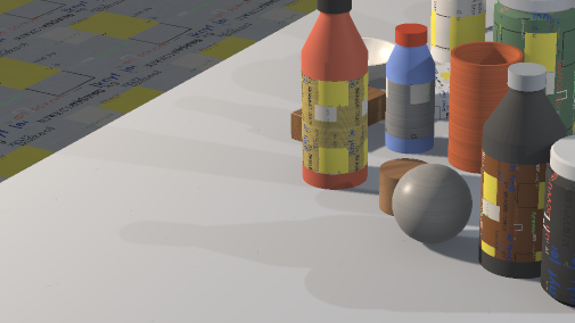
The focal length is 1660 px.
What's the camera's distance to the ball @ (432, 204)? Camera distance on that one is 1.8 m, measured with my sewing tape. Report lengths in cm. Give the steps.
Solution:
Distance from the camera ≈ 180.0 cm (given)
There's nothing to calculate: the depth is 180.0 cm.
